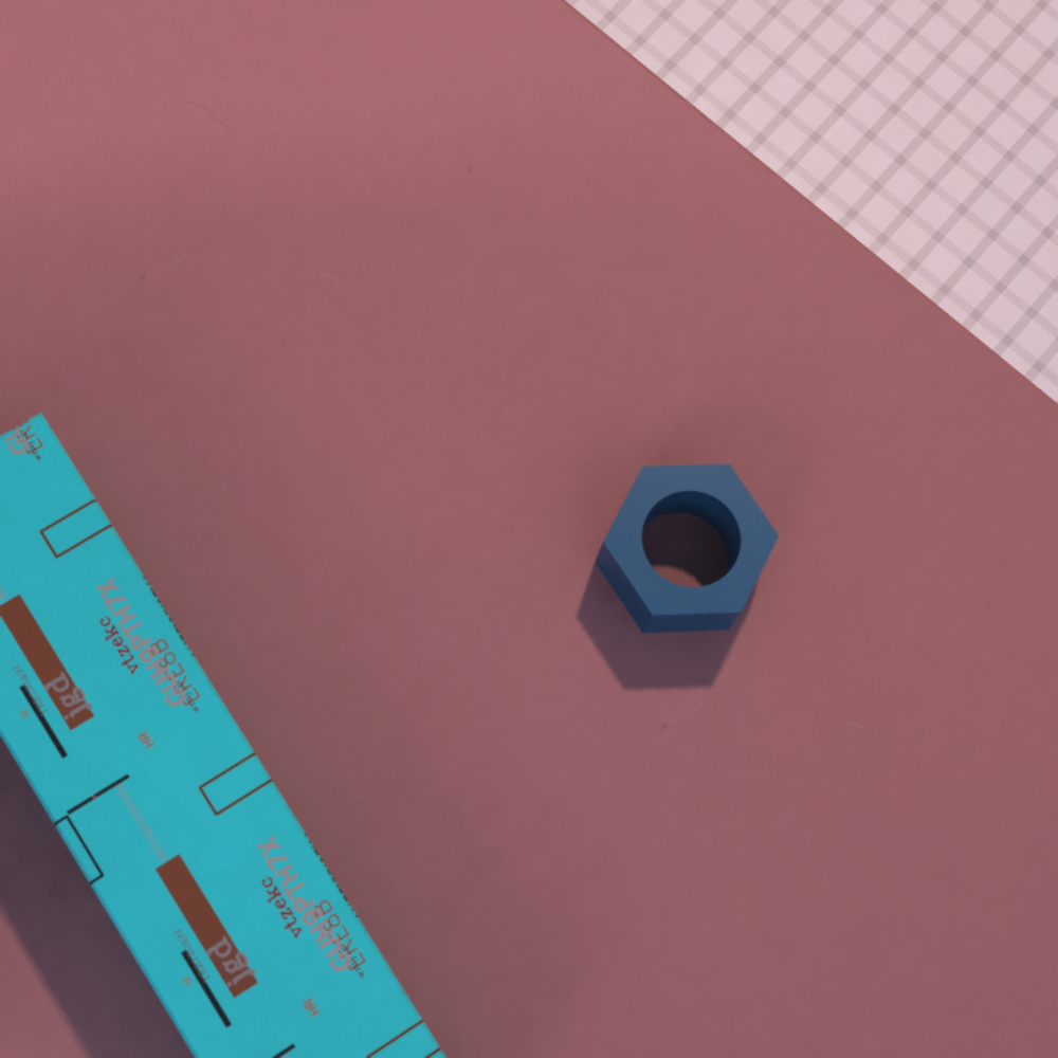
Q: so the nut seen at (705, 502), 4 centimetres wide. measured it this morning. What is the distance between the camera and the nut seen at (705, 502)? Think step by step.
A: Physical size ≈ 4.0 cm (your figure)
Edges: (618, 514), (755, 582)
Size in pixels = √((755 − 618)² + (582 − 514)²) = 153 px
Focal length ≈ 2190 px
Depth = focal length × physical size / size in pixels = 2190 × 4.0 / 153 = 57.3 cm
